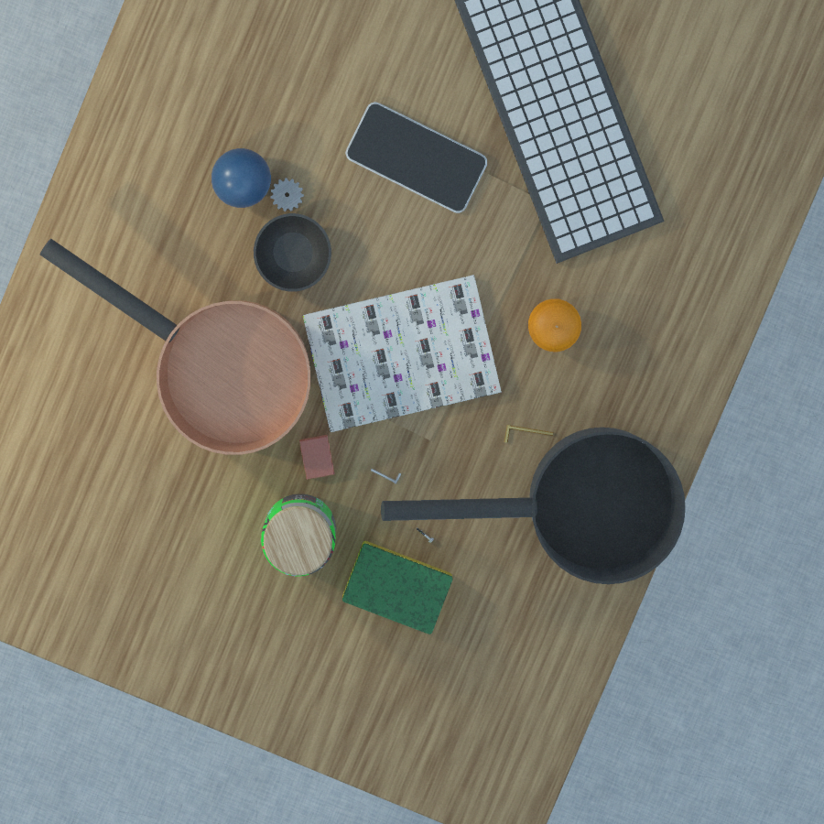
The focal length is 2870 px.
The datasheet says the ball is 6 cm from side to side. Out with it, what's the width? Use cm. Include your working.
Physical span ≈ 6.0 cm, as given
So the width is 6.0 cm.
